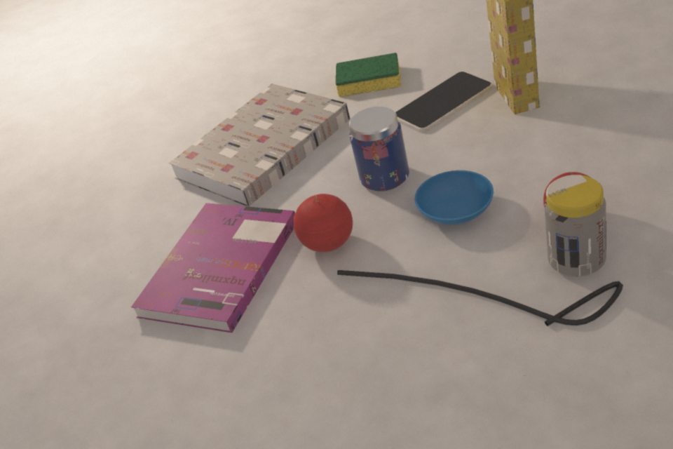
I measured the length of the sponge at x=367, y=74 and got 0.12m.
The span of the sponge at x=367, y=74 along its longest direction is 0.12m.
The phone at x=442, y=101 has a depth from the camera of 1.5m.
